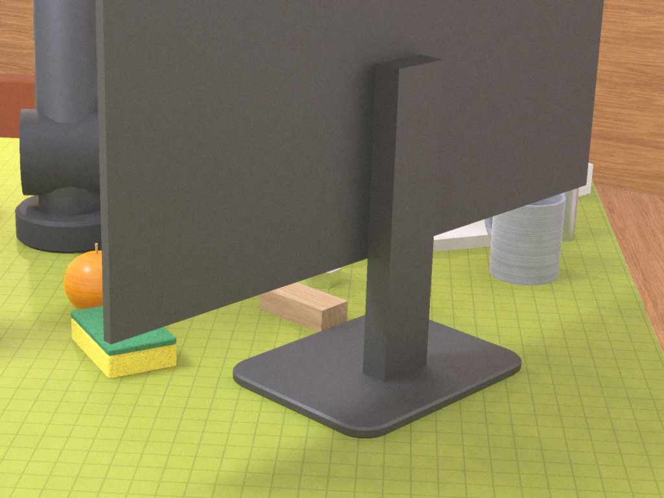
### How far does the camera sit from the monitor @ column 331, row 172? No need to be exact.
Approximately 113 cm

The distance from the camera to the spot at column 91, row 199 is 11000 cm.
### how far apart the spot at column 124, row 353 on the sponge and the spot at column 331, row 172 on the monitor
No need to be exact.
Approximately 25 cm

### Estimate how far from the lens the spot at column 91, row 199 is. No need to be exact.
Roughly 153 cm. The 11000 cm figure must have the wrong number or unit.

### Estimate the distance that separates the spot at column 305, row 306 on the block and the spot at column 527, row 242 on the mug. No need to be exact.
Approximately 26 cm

